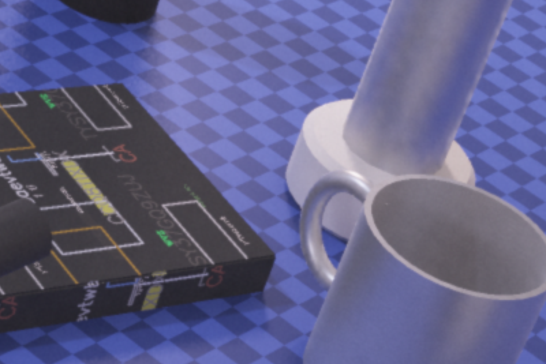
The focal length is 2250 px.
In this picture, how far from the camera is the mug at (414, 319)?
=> About 91.4 cm
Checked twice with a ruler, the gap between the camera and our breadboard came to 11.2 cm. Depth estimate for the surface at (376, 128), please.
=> About 105.3 cm
